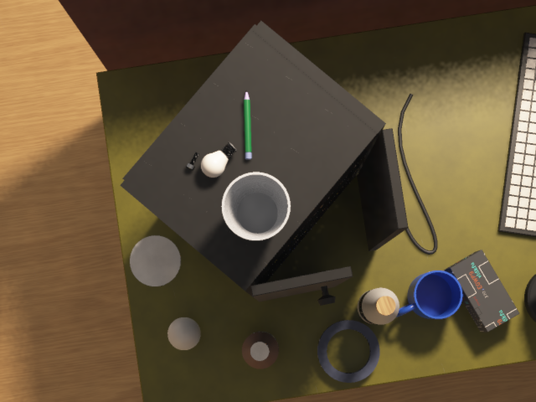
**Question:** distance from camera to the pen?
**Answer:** 159 centimeters

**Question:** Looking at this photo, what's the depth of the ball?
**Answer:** 204 centimeters

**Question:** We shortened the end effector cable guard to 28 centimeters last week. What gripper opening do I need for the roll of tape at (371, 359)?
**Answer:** 11 centimeters

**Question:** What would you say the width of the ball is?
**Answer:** 6 centimeters

